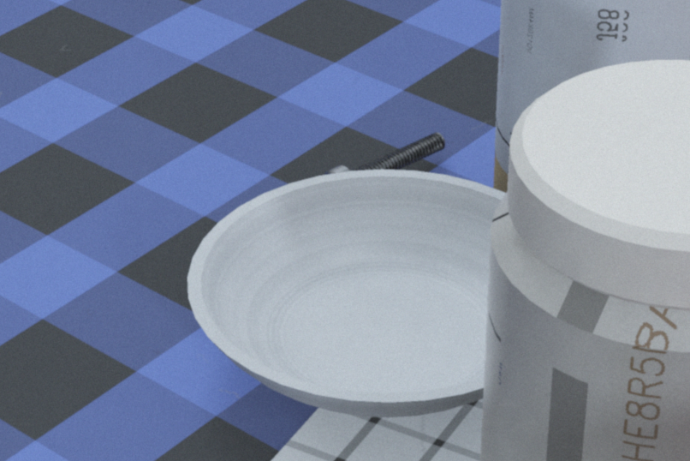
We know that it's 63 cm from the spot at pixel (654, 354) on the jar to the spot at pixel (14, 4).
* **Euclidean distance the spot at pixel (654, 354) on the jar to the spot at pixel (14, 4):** 63 cm.
